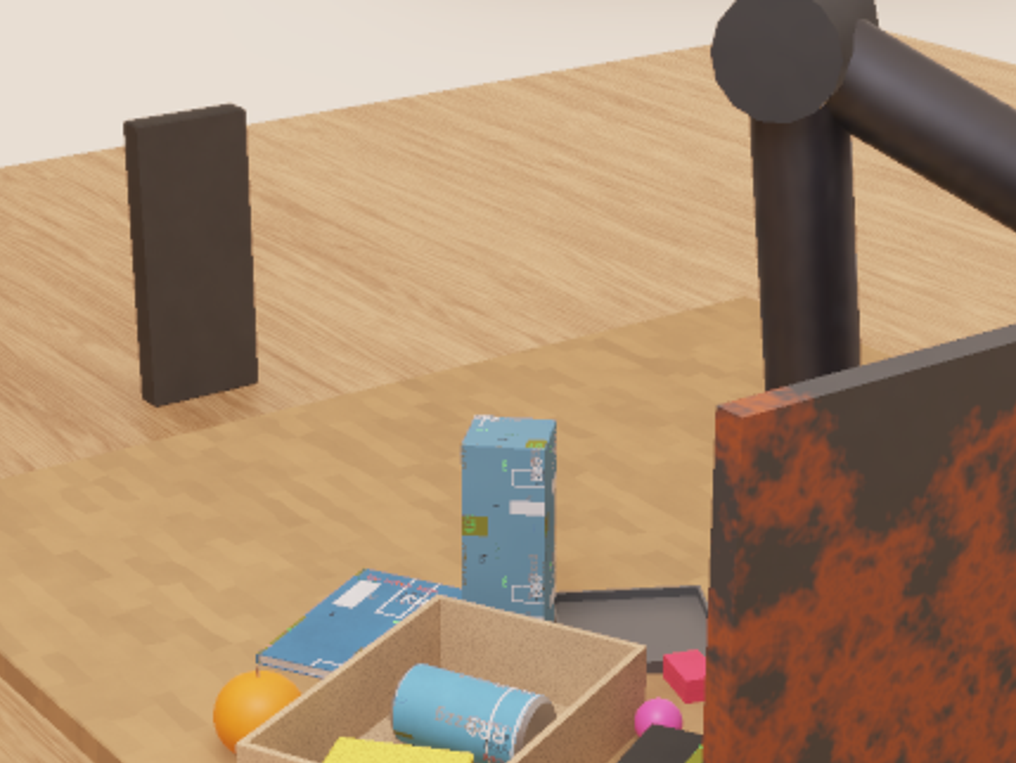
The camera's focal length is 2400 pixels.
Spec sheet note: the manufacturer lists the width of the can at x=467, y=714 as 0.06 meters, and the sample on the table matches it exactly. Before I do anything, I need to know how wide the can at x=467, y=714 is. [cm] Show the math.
True size = 6.0 cm (from the question)
No estimate is needed, so the answer is 6.0 cm.
